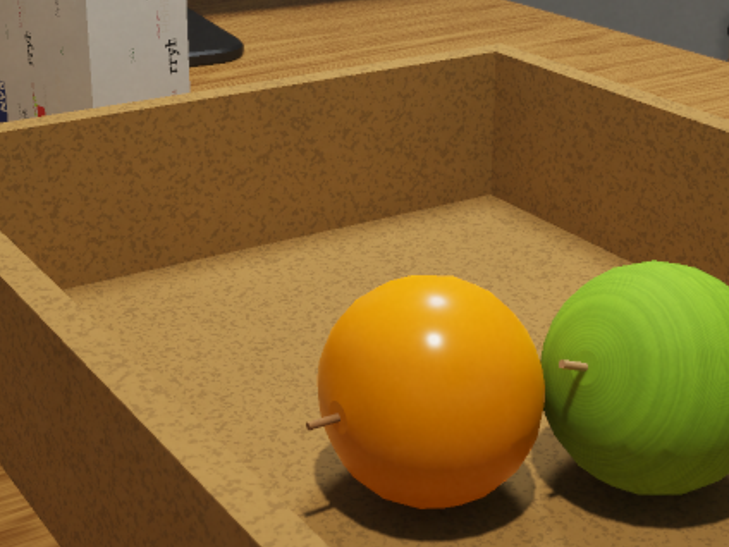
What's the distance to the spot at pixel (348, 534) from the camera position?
16.7 in
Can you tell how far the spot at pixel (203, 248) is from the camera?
24.3 in
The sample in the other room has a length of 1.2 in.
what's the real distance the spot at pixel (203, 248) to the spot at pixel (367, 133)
3.7 in
